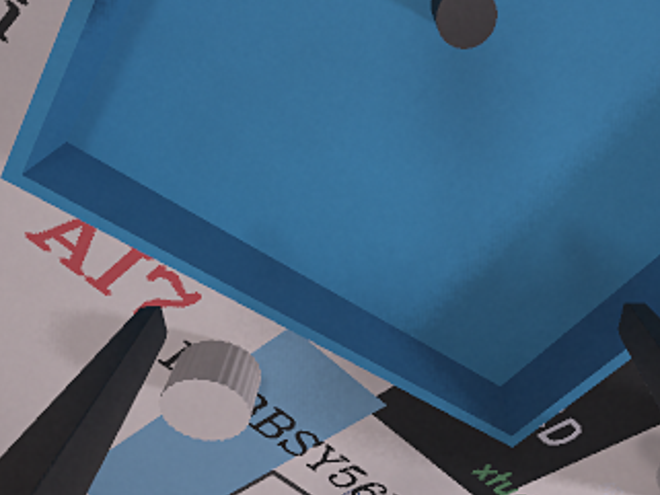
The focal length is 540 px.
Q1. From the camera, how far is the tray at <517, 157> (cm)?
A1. 18.4 cm

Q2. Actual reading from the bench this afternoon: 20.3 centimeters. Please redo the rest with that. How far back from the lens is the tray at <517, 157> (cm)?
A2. 20.3 cm

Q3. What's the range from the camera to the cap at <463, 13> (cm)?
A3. 15.3 cm

